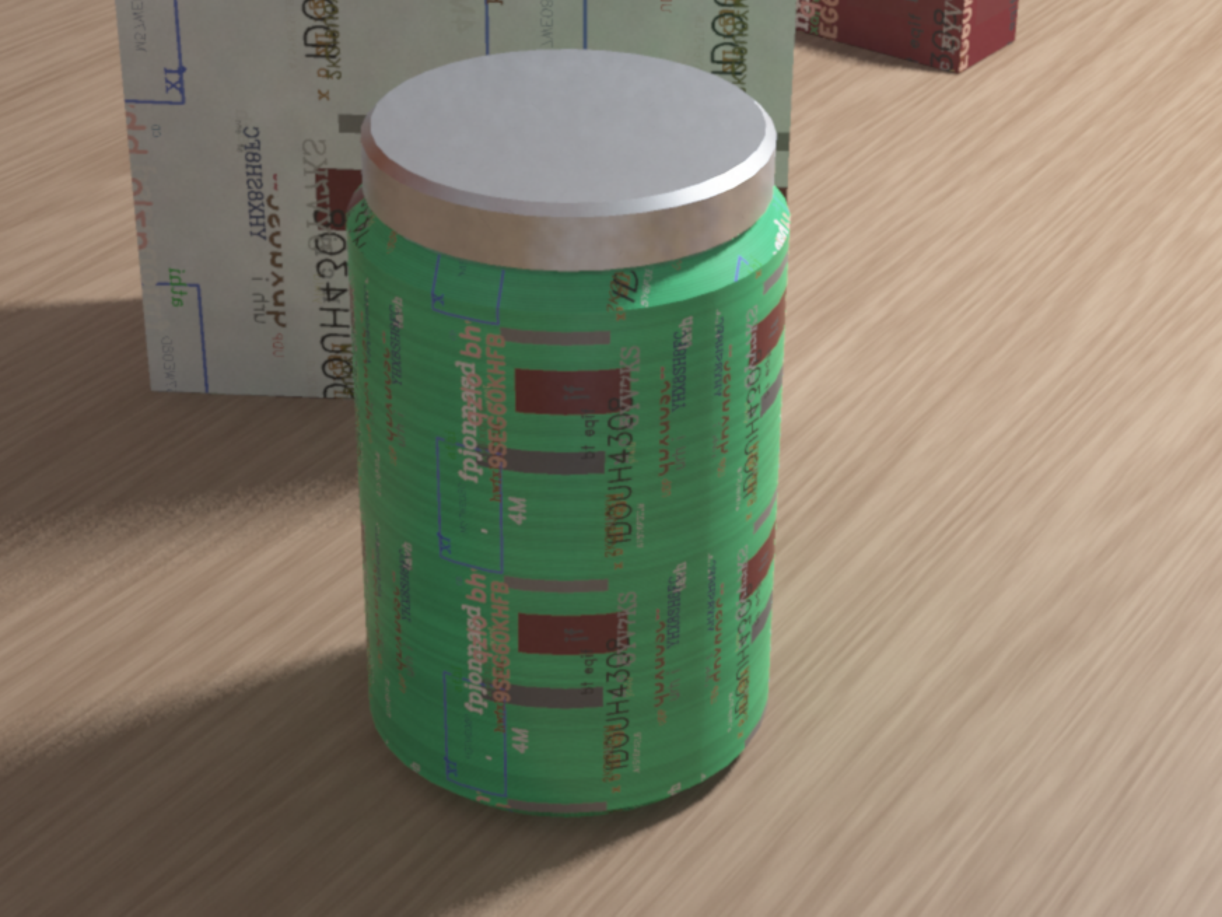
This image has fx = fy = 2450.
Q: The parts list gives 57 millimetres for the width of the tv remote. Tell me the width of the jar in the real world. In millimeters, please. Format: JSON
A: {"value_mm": 86}
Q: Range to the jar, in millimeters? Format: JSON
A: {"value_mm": 468}
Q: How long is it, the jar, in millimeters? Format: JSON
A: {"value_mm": 161}
